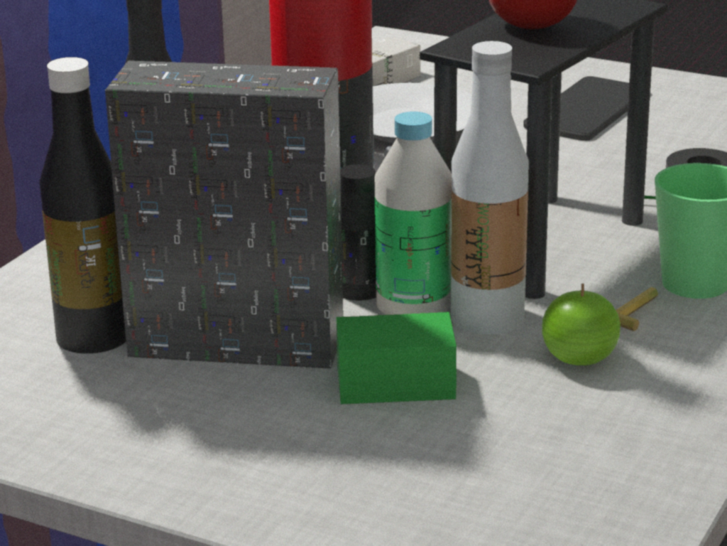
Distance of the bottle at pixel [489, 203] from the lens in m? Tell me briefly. It's 1.38 metres away.
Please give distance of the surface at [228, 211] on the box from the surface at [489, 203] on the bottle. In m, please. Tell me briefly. Roughly 0.2 metres in a straight line.
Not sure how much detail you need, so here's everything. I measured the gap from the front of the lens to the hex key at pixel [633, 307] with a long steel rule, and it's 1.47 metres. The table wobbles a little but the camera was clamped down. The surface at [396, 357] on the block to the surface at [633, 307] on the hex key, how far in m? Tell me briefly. I get 0.24 metres.
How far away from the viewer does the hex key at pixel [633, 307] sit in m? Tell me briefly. The camera is 1.47 metres from the hex key at pixel [633, 307].
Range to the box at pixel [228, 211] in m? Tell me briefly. 1.35 metres from the camera.
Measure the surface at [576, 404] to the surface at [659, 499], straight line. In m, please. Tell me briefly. I get 0.14 metres.
